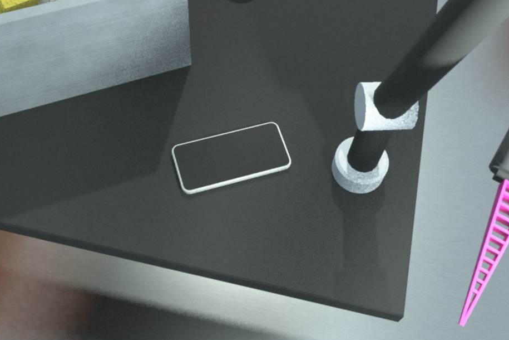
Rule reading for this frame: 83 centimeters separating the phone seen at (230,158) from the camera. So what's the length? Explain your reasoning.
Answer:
Depth ≈ 83.0 cm (from the question)
Edge pixels: (177, 171), (284, 143)
Size in pixels = √((284 − 177)² + (171 − 143)²) = 111 px
Focal length ≈ 640 px
True size = depth × size in pixels / focal length = 83.0 × 111 / 640 = 14.4 cm
